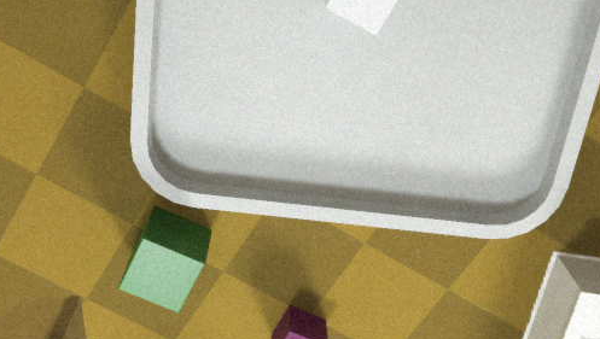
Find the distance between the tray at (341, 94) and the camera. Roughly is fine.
30 centimetres
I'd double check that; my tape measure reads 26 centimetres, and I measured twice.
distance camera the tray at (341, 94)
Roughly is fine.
26 centimetres
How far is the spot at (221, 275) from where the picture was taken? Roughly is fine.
30 centimetres
